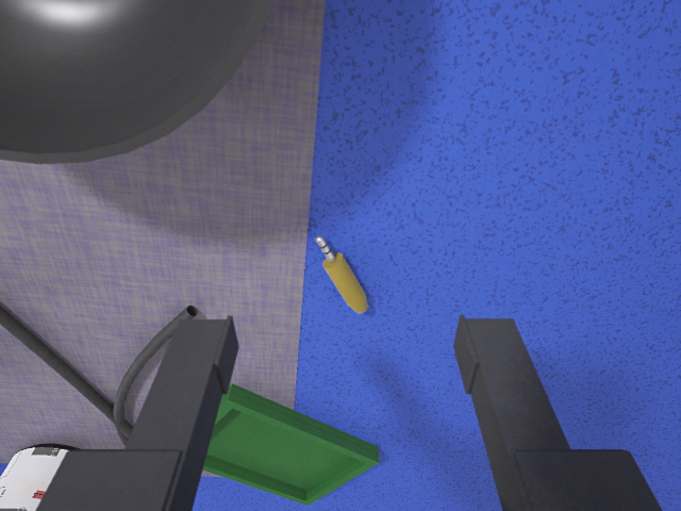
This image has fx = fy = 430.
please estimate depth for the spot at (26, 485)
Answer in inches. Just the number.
10.6
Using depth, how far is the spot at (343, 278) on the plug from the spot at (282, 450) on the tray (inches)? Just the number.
6.4
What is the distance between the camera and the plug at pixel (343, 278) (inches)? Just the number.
7.6
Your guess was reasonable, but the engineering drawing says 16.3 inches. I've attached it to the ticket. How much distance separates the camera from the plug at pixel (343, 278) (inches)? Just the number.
16.3
